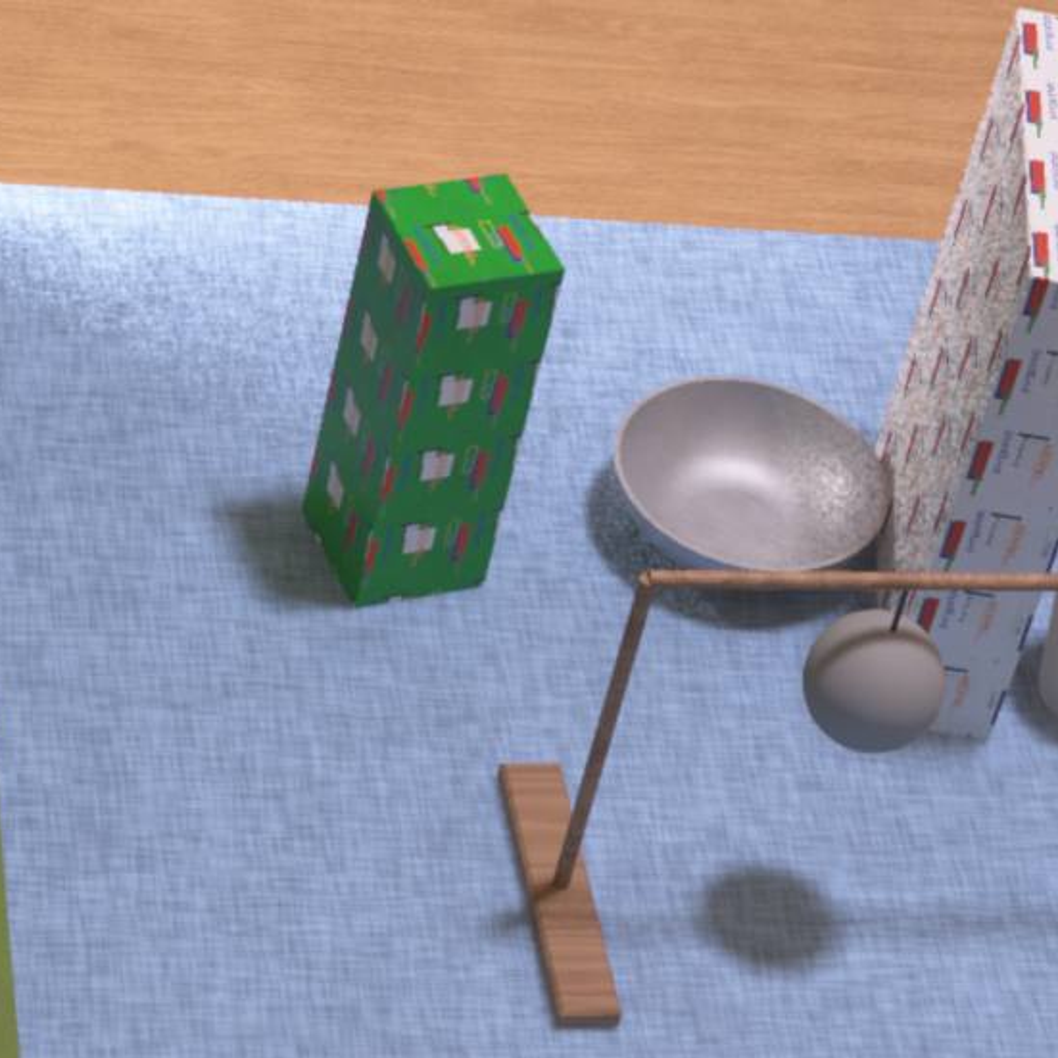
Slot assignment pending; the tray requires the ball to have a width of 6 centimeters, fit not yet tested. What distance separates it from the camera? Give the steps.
Actual size ≈ 6.5 cm
Opposite edges: (803, 682), (943, 682)
Apparent size = 943 - 803 = 140 px
Focal length ≈ 5160 px
Depth = focal length · actual size / apparent size = 5160 · 6.5 / 140 = 239.6 cm
